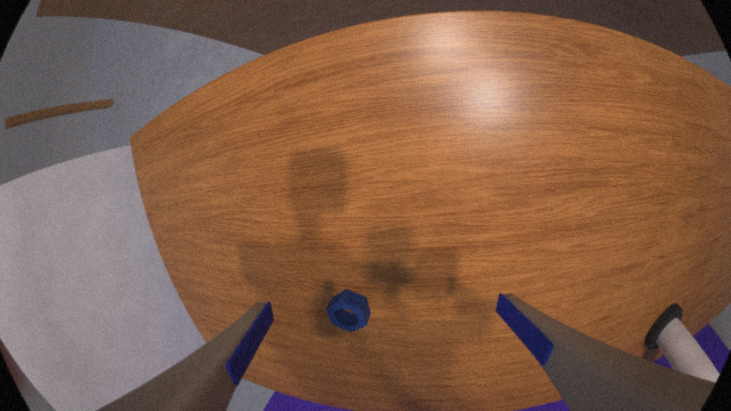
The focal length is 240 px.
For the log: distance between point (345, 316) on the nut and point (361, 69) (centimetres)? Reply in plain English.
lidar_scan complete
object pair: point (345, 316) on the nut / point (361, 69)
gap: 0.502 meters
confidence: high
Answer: From what you told me, 50.2 cm.
